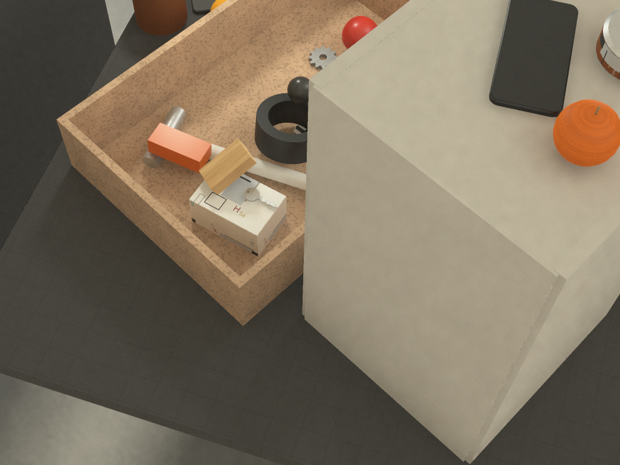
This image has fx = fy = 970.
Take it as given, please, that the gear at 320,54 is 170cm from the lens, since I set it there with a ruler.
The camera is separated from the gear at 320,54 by 170cm.
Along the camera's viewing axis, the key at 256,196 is 147.6cm out.
